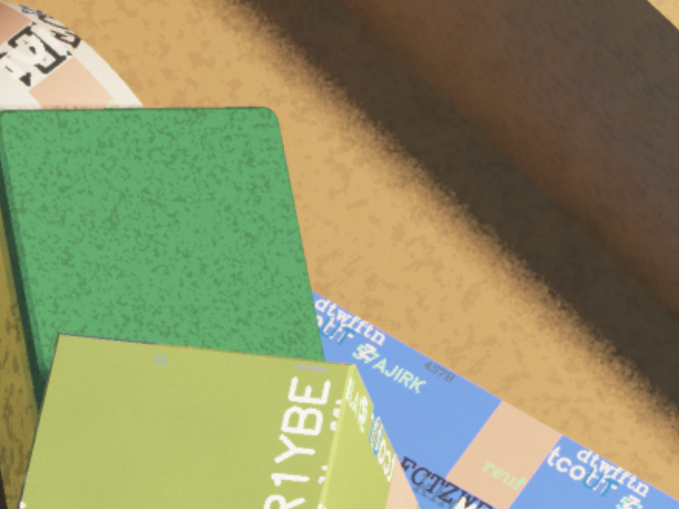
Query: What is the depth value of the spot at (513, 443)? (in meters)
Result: around 1.9 m
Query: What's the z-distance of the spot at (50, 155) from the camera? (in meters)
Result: around 1.83 m
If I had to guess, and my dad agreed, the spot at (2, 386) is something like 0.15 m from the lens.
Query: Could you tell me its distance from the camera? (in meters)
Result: around 1.83 m
